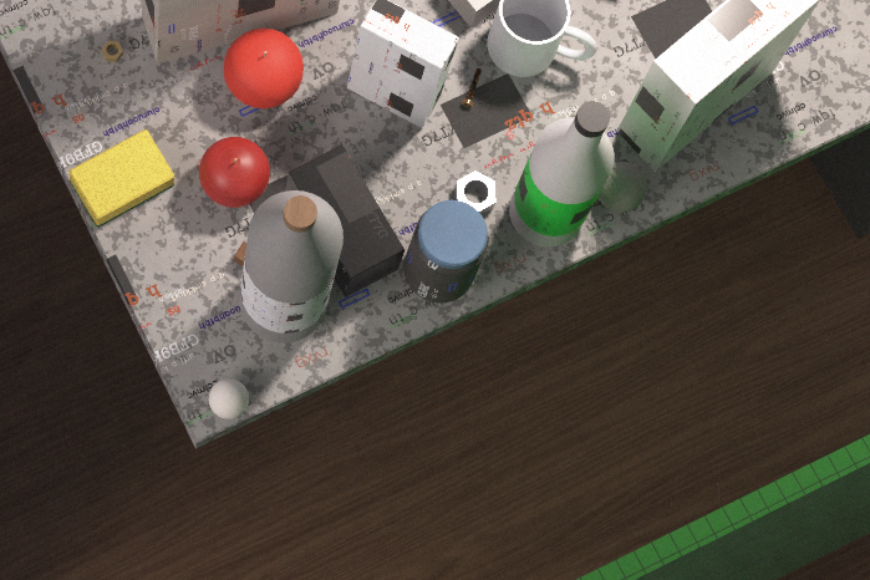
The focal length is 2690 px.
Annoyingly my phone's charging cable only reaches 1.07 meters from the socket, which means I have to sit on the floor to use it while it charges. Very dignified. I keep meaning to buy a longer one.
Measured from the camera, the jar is 2.58 meters away.
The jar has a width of 0.07 meters.
